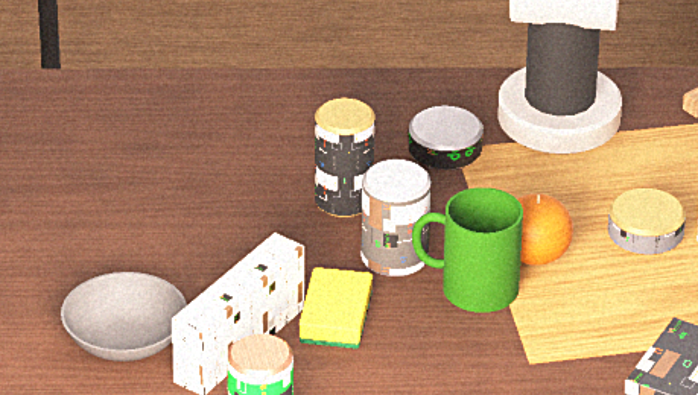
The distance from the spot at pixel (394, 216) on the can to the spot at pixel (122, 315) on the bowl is 0.31 m.
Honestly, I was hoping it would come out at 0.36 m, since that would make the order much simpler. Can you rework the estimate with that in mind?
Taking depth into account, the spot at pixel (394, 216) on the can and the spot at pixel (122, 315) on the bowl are 0.31 m apart.
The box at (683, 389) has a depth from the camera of 3.46 m.
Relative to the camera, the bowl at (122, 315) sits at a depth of 3.66 m.
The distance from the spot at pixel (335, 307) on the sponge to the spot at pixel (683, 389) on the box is 0.4 m.
